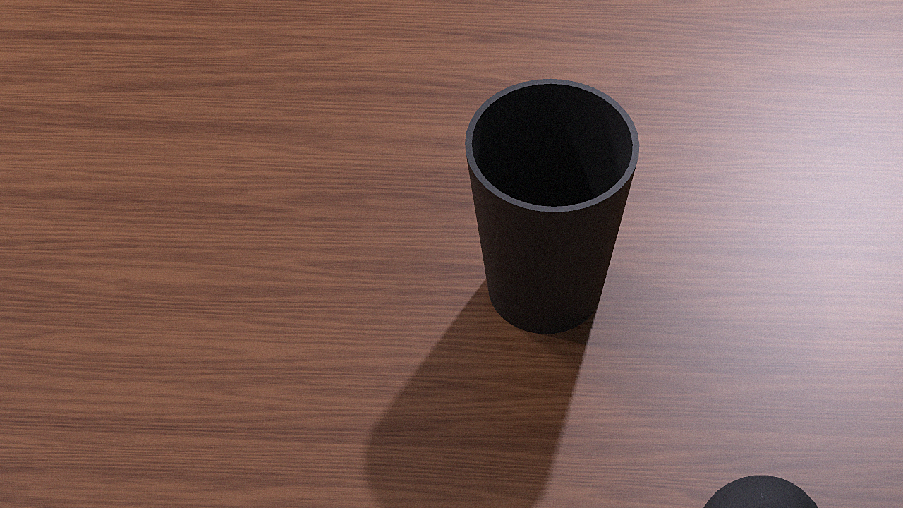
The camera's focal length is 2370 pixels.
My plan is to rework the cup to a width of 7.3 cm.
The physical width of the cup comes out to 7 cm.
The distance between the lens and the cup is 110.5 cm.
